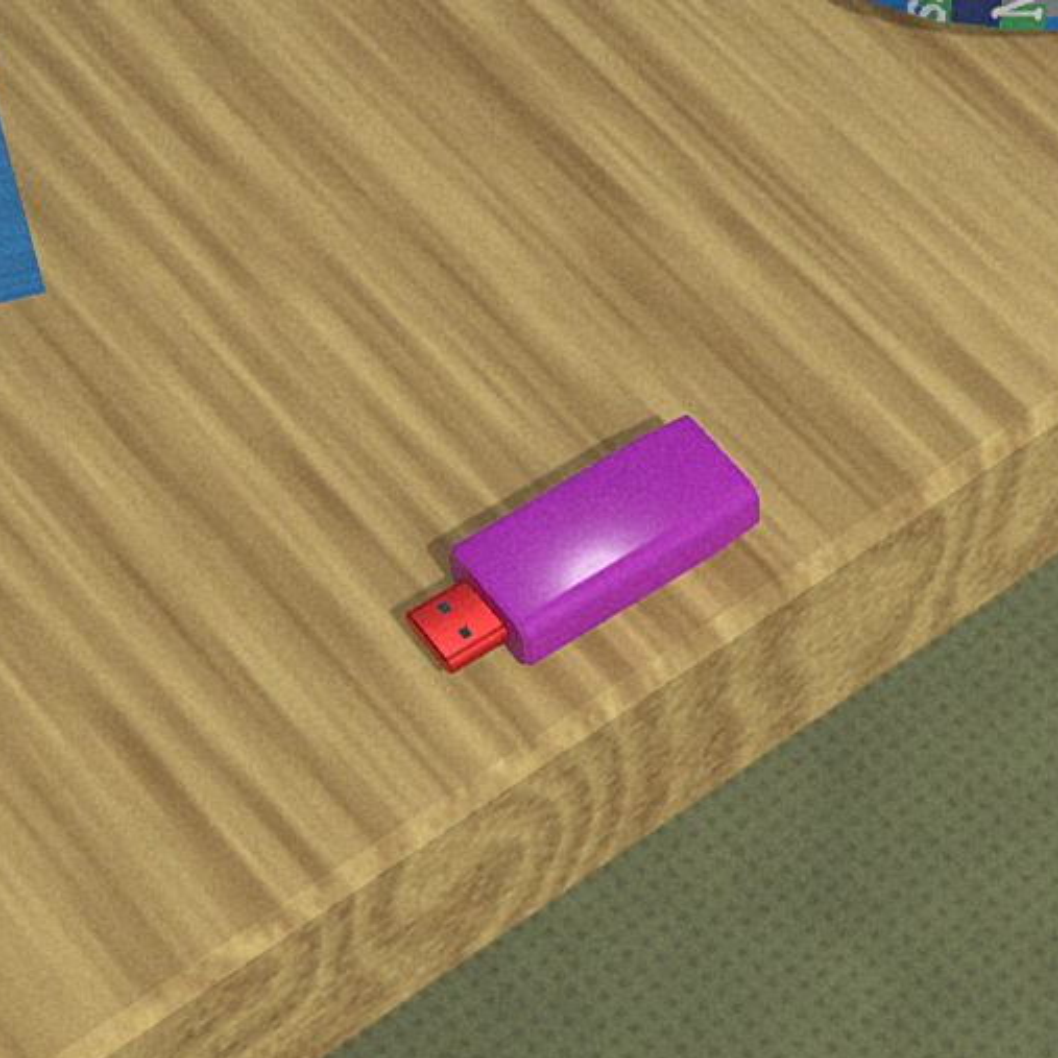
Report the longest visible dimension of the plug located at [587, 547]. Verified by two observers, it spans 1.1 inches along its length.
1.1 inches
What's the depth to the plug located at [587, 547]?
9.4 inches
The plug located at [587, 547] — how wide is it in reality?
0.4 inches
